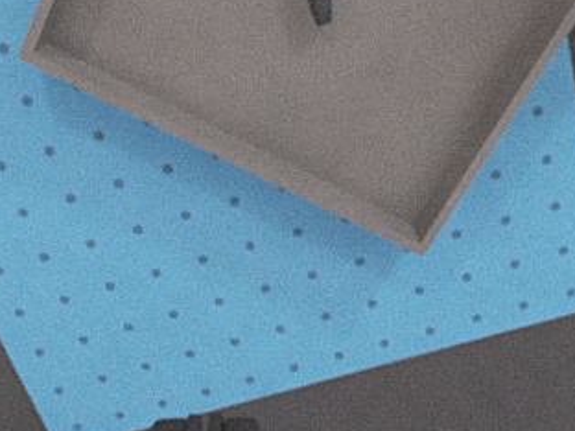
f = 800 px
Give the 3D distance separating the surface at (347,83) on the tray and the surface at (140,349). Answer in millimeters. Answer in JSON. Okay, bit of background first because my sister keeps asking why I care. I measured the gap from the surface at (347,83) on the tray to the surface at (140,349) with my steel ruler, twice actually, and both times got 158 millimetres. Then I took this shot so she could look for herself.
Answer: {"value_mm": 158}
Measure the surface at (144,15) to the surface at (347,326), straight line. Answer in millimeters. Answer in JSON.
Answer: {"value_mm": 166}
